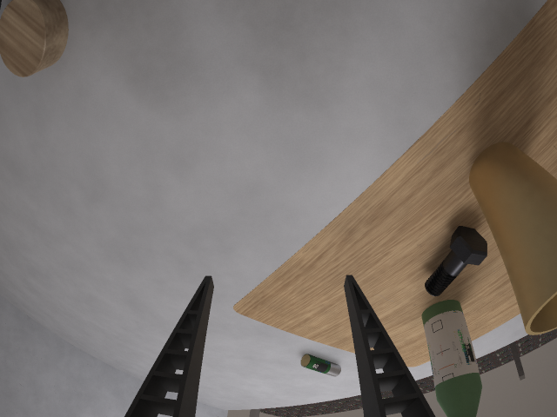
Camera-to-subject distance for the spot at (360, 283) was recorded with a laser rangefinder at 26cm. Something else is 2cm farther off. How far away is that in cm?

28cm

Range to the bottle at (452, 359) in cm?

approximately 22cm

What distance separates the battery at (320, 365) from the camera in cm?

approximately 37cm

